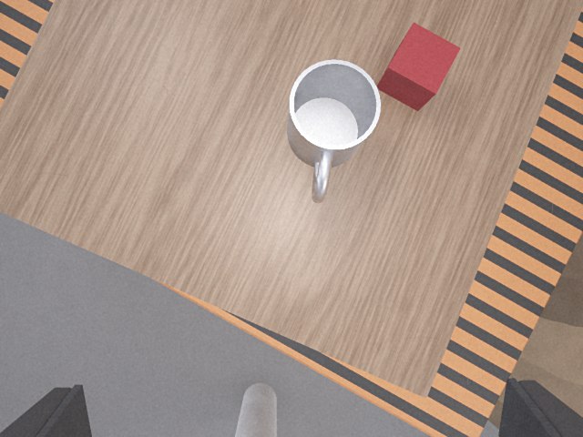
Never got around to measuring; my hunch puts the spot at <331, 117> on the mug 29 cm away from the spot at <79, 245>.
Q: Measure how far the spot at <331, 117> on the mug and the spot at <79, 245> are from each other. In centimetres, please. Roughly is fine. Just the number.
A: 25
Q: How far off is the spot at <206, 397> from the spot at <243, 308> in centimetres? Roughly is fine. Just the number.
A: 89
